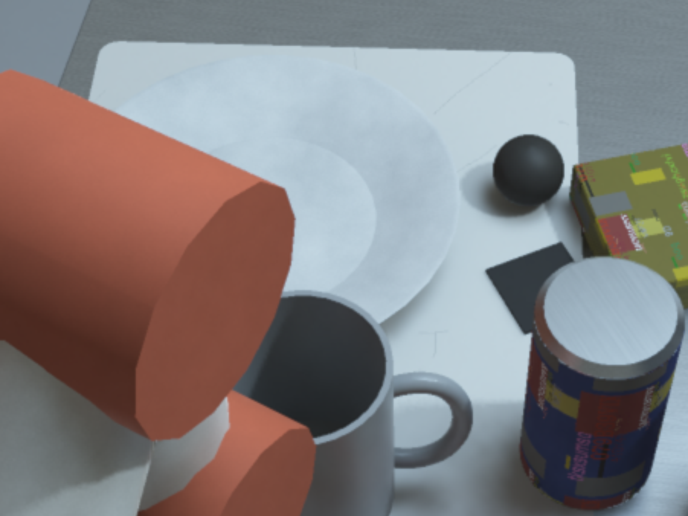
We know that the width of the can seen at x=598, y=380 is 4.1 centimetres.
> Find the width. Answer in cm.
4.1 centimetres
